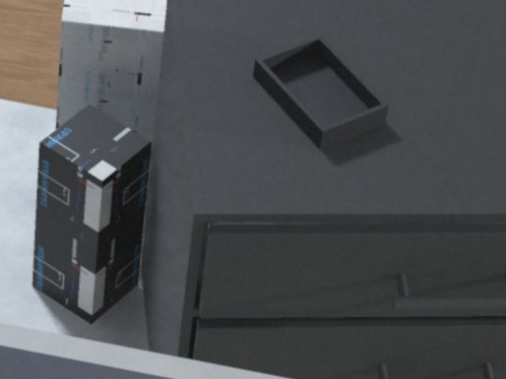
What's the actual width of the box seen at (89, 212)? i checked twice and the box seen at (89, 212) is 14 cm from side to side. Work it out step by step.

Real span ~ 14.0 cm (from the question)
Answer: 14.0 cm
